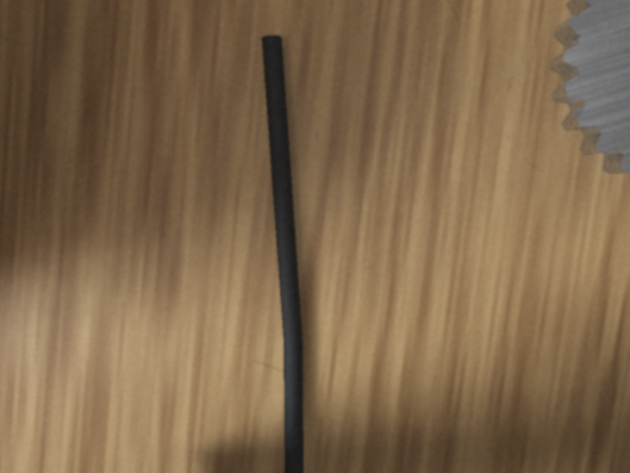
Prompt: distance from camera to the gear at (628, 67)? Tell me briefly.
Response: The camera is 3.7 inches from the gear at (628, 67).

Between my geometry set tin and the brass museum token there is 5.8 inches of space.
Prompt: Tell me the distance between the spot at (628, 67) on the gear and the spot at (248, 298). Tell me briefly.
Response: Around 3.3 inches.

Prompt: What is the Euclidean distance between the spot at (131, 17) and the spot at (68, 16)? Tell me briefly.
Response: About 0.5 inches.

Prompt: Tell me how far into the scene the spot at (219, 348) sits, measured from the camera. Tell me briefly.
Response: 4.4 inches or so.

